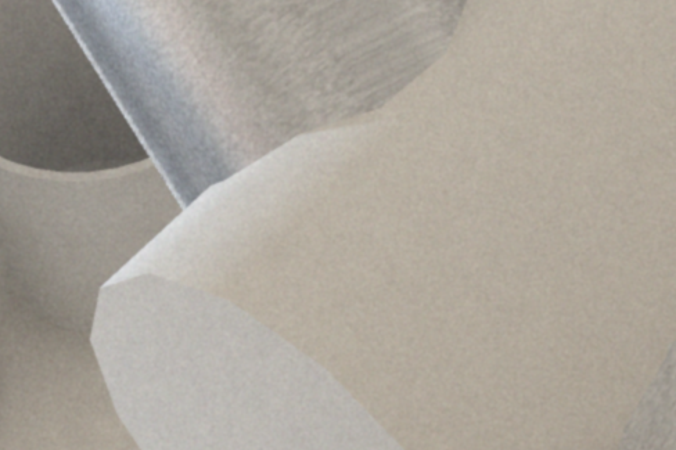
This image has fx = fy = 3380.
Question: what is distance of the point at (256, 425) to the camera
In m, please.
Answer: 0.482 metres

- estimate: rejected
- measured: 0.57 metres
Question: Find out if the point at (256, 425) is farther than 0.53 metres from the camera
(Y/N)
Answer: Y

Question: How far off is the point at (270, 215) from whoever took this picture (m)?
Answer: 0.56 metres

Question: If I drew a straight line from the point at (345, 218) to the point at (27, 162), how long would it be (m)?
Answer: 0.63 metres

